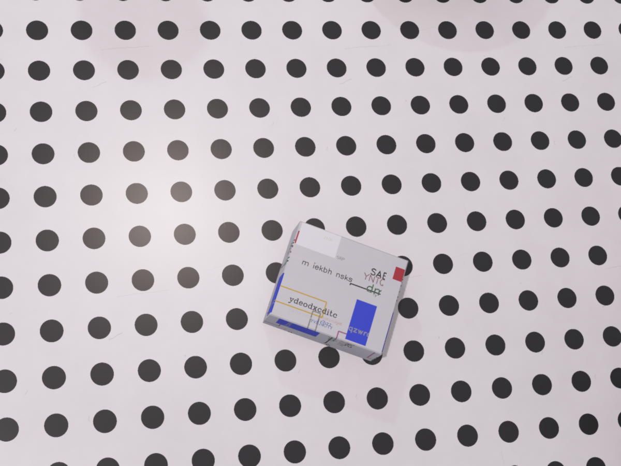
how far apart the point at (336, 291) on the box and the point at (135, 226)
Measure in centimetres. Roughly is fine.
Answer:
15 cm.
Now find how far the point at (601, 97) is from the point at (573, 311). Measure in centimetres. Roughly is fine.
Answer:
18 cm.
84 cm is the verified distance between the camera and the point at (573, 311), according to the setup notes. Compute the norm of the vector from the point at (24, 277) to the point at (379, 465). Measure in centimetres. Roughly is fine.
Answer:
28 cm.
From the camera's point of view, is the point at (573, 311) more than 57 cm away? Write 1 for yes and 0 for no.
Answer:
1
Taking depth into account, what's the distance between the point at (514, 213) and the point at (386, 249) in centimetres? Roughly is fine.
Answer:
11 cm.
